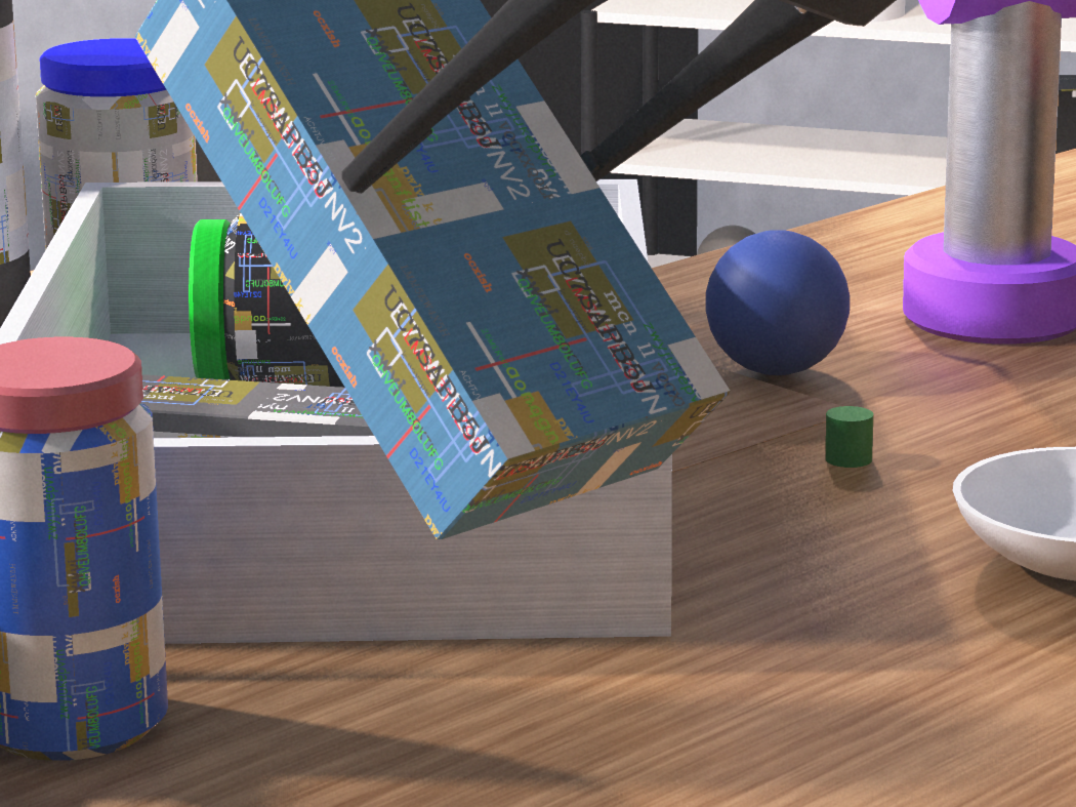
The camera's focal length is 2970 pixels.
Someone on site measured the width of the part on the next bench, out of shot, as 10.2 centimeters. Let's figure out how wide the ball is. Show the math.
Depth ≈ 134.7 cm
Endpoints: (708, 319), (846, 285)
Apparent span = √((846 - 708)² + (319 - 285)²) = 142 px
True span = depth × apparent span / focal length = 134.7 × 142 / 2970 = 6.4 cm
